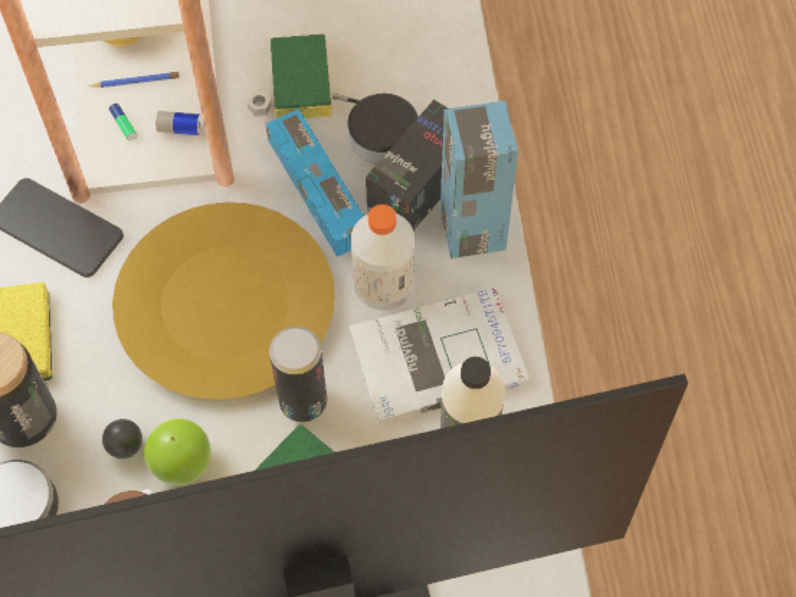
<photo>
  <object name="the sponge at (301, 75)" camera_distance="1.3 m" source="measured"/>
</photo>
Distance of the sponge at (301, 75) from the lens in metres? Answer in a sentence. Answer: No need to estimate: it's 1.3 m.
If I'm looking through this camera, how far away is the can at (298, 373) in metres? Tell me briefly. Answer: Depth: 1.08 m.
